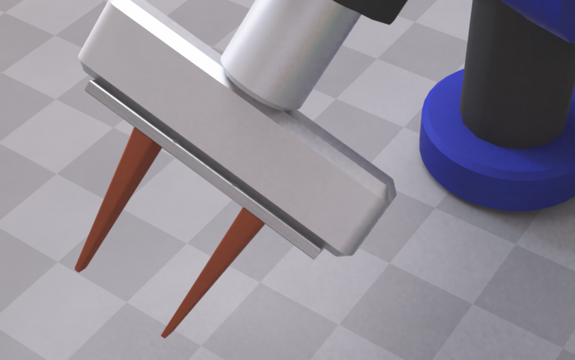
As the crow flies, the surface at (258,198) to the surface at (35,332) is 20.6cm.
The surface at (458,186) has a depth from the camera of 65.6cm.
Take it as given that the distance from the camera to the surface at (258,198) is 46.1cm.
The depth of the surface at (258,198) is 46.1cm.
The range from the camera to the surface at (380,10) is 41.8cm.
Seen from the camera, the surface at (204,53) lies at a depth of 45.5cm.
